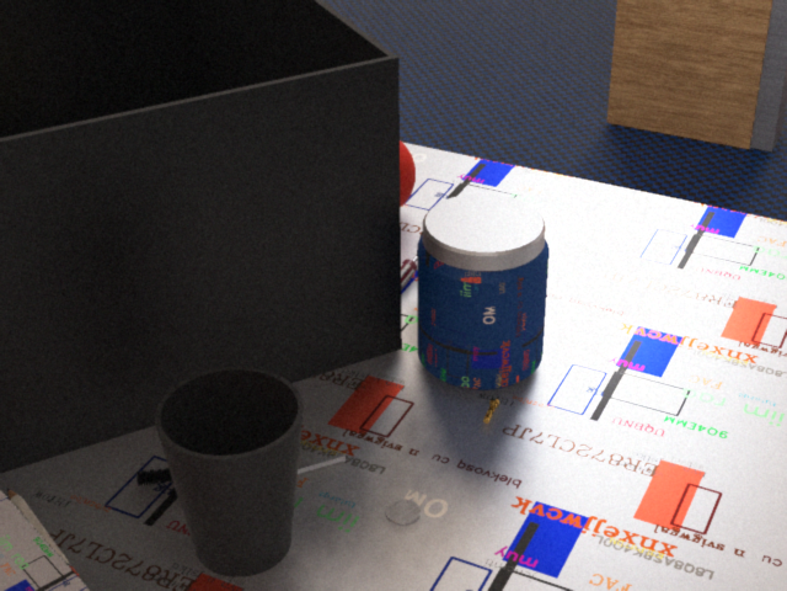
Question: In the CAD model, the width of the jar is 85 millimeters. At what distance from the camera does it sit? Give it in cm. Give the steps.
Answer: Actual size ≈ 8.5 cm (as stated)
Endpoints: (417, 291), (546, 291)
Size in pixels = 546 - 417 = 129 px
Focal length ≈ 1270 px
Depth = focal length * actual size / size in pixels = 1270 * 8.5 / 129 = 83.7 cm
